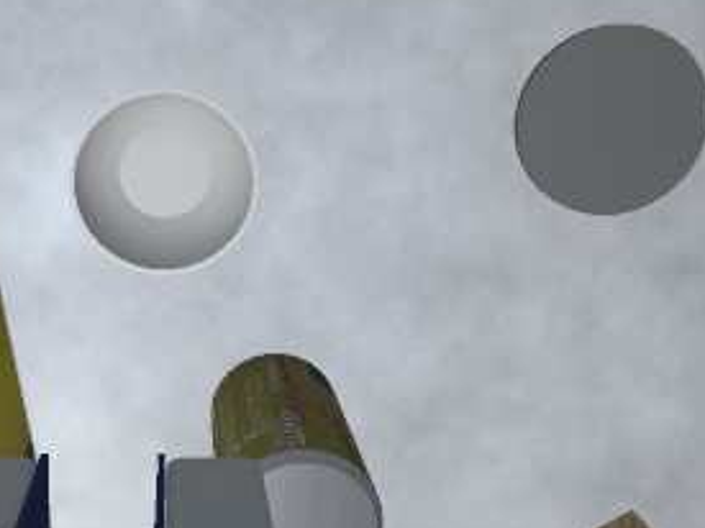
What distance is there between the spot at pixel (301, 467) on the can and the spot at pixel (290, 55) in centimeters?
20.8
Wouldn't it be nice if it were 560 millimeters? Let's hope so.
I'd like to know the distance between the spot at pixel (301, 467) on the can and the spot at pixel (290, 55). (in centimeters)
20.8
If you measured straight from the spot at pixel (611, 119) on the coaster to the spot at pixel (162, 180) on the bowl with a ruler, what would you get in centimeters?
24.6
